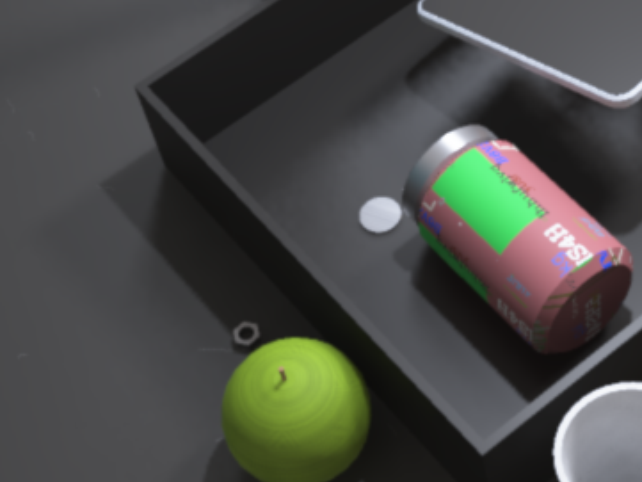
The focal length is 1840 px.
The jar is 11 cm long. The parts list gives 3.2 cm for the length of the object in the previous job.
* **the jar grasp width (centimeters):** 5.6
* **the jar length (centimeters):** 11
